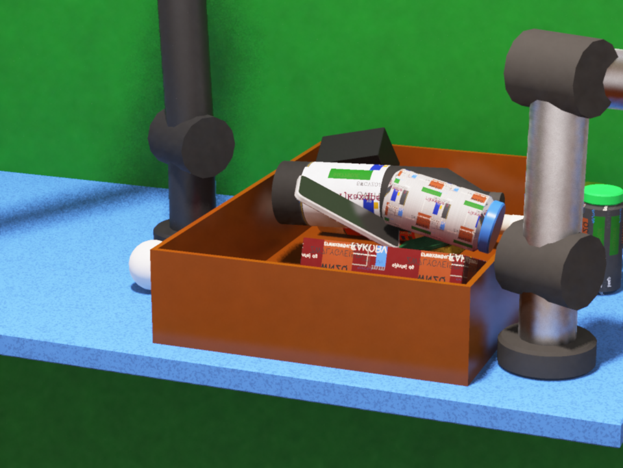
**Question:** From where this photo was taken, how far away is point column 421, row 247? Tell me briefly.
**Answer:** Estimated at 2.23 meters.

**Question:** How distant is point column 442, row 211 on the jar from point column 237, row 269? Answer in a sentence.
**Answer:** That's roughly 0.3 meters.

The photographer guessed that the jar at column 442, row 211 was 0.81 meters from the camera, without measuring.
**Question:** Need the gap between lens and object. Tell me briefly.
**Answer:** 2.16 meters from the camera.

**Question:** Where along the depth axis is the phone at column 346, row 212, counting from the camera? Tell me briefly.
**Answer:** 2.2 meters, roughly.

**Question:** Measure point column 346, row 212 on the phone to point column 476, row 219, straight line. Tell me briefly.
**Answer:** Roughly 0.17 meters.

